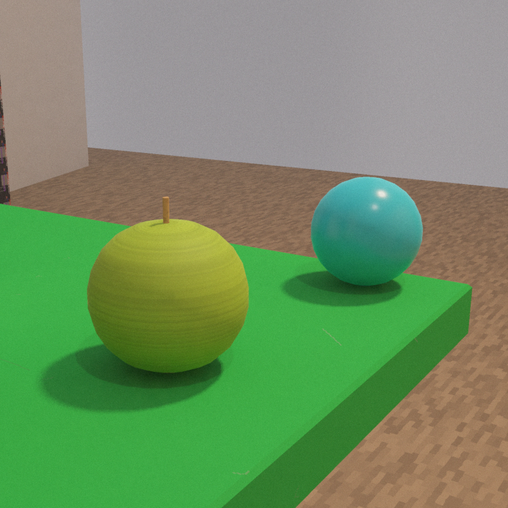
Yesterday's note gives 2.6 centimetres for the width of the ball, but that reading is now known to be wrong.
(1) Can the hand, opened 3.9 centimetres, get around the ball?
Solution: No.
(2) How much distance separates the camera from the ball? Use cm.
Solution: 37.6 centimetres.
